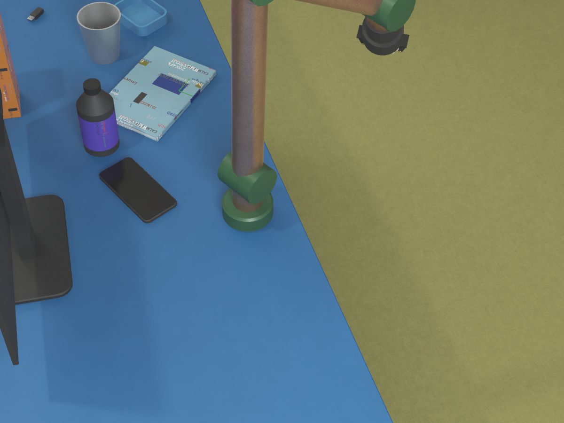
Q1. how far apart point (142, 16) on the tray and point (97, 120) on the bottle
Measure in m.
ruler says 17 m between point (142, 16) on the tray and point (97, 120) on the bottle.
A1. About 0.41 m, going by the photo. Is 17 m a typo?

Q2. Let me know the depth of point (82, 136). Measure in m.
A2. 1.83 m

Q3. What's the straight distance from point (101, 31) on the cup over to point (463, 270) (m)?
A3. 1.32 m

